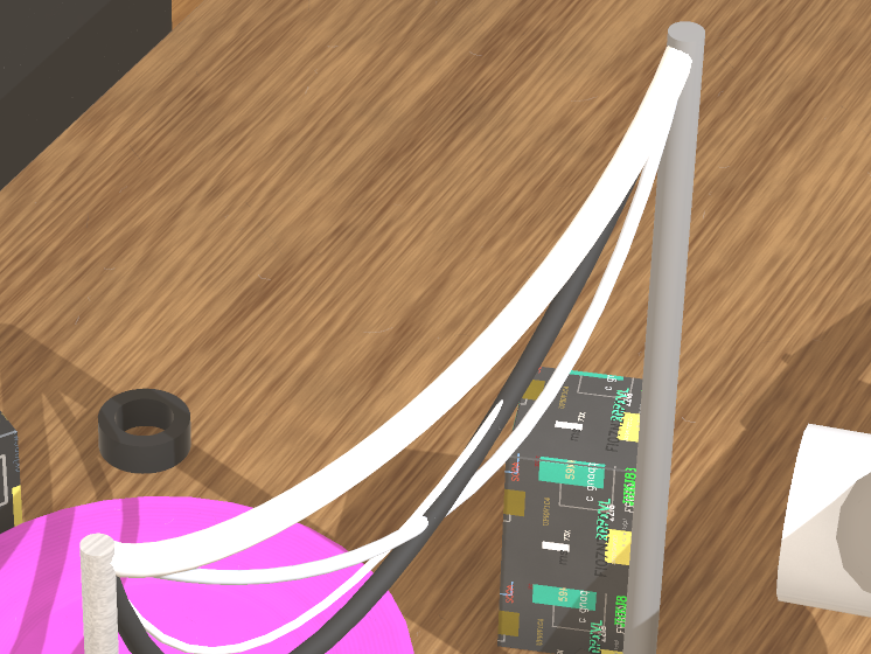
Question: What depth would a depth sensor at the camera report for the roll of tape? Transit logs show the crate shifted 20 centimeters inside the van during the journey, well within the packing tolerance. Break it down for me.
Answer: Actual size ≈ 4.9 cm
Endpoints: (98, 431), (189, 431)
Size in the image = 189 - 98 = 91 px
Focal length ≈ 3810 px
Depth = focal length × actual size / size in the image = 3810 × 4.9 / 91 = 205.2 cm
